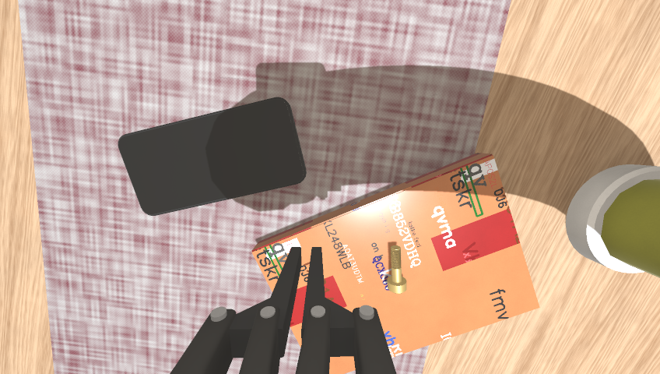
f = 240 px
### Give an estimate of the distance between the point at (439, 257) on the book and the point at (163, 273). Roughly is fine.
25 centimeters or so.

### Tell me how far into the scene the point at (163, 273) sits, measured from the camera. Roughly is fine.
That's 23 centimeters.

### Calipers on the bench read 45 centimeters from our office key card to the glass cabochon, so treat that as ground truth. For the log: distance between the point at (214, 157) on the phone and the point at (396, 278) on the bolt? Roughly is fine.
About 18 centimeters apart.

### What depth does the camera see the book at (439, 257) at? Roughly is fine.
Its depth is about 20 centimeters.

